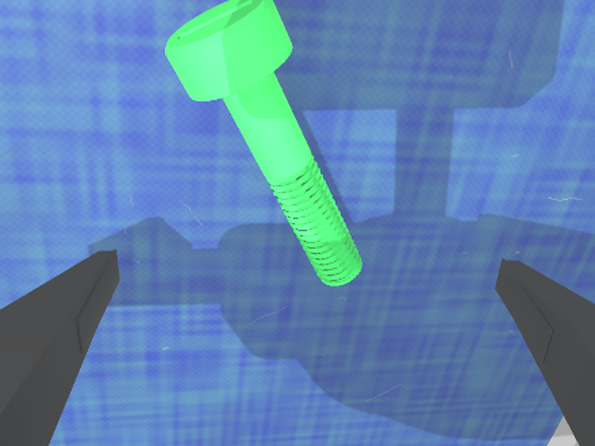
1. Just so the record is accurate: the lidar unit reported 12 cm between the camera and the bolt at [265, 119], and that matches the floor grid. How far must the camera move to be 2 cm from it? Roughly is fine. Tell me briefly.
That would be 10 cm.
